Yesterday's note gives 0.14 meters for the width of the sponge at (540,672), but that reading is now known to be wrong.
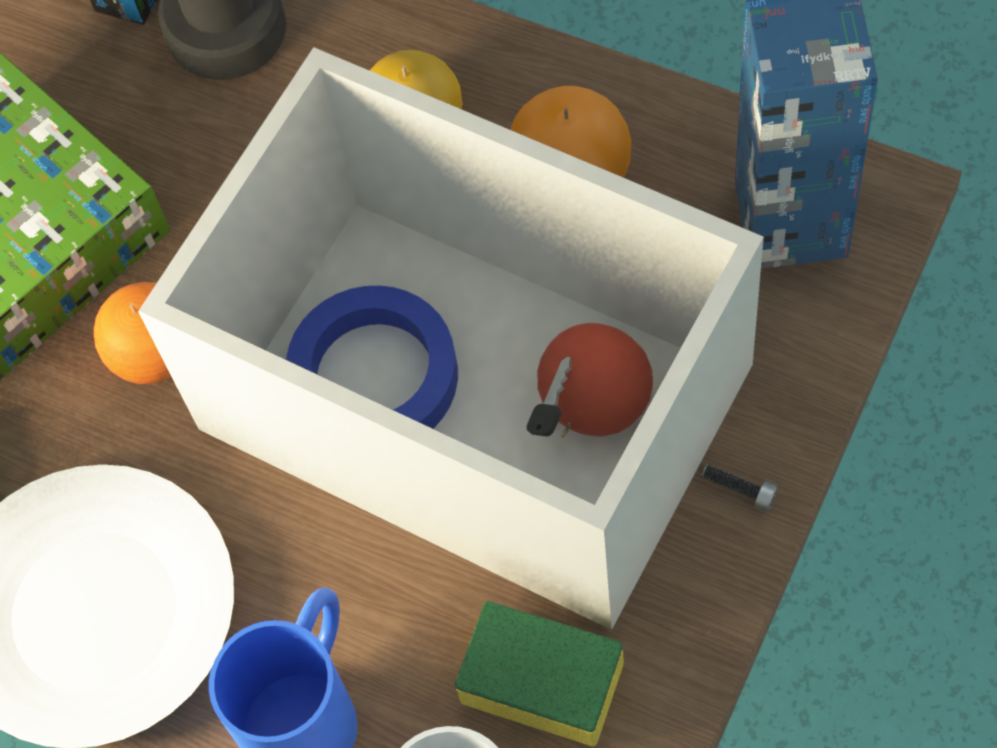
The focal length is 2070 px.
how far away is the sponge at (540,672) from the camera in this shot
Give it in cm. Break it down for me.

Actual span ≈ 6.3 cm
Edges: (523, 723), (556, 621)
Apparent span = √((556 - 523)² + (723 - 621)²) = 107 px
Depth = focal length × actual span / apparent span = 2070 × 6.3 / 107 = 121.9 cm
